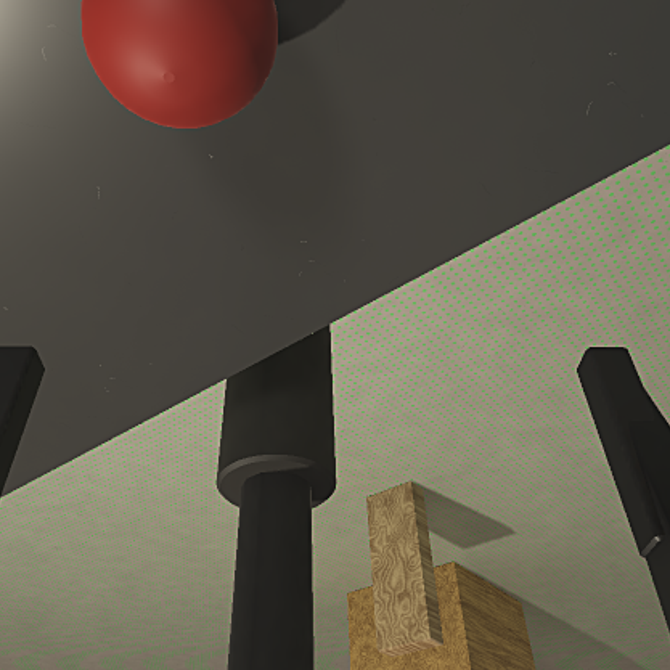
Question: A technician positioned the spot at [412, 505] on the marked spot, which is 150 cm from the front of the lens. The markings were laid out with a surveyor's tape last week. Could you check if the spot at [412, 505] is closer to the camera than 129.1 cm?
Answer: no

